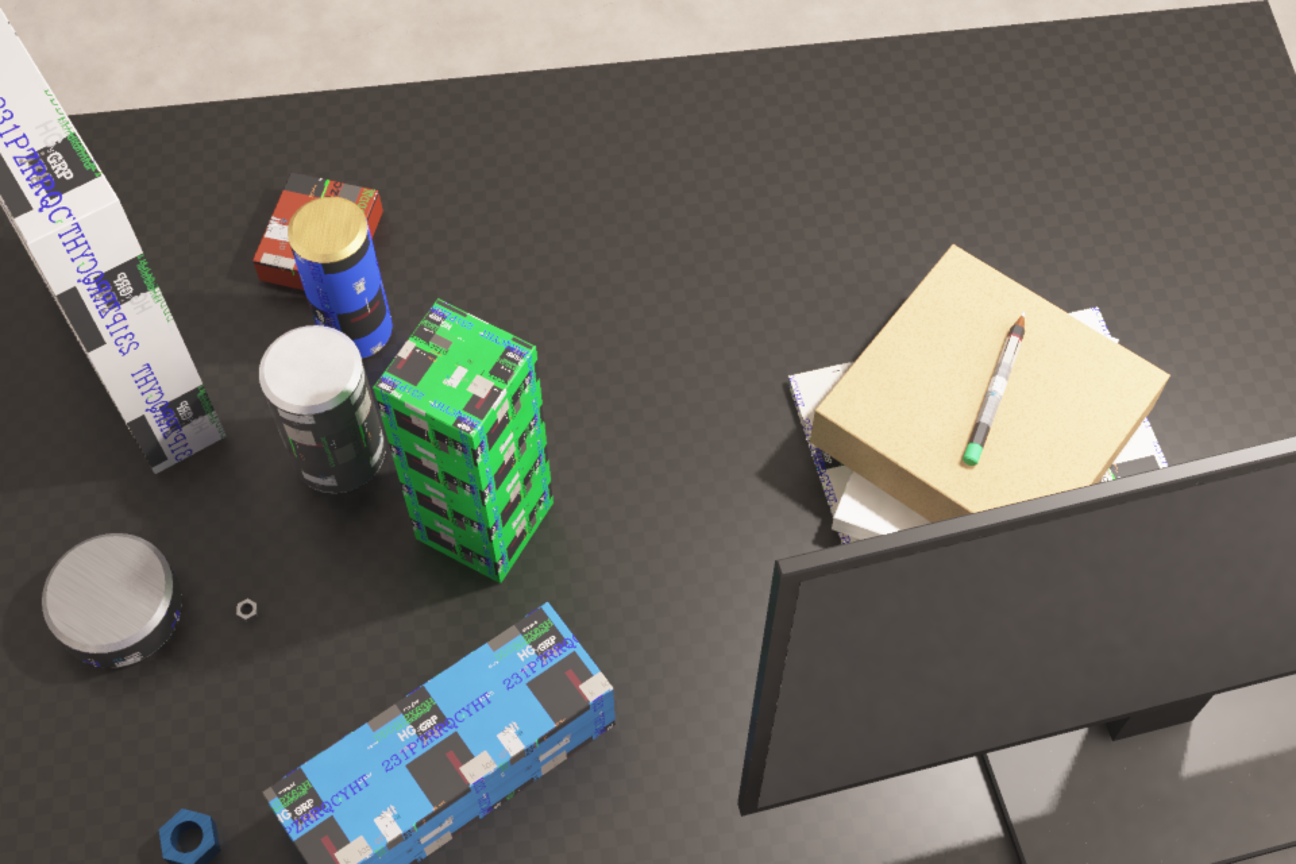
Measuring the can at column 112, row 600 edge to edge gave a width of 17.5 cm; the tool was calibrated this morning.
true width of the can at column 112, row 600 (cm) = 17.5
